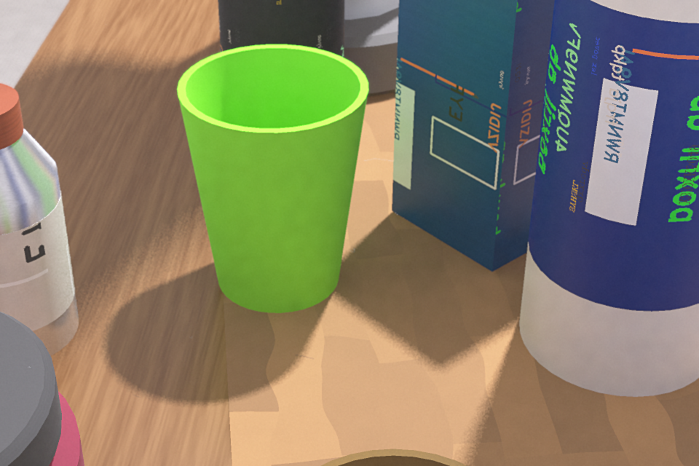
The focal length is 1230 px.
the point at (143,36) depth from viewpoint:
28 in
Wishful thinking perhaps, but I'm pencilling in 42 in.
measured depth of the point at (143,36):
28 in
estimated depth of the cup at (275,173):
18 in
